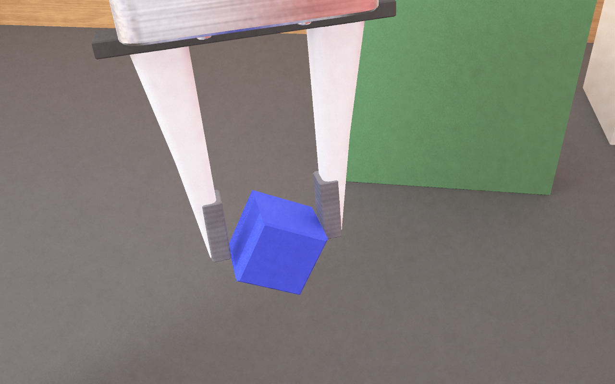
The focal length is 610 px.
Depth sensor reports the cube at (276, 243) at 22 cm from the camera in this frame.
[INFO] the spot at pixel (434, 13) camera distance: 142.5 cm
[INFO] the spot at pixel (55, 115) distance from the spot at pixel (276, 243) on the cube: 212.8 cm
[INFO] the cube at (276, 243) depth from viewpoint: 22 cm
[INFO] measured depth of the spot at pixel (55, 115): 213.8 cm
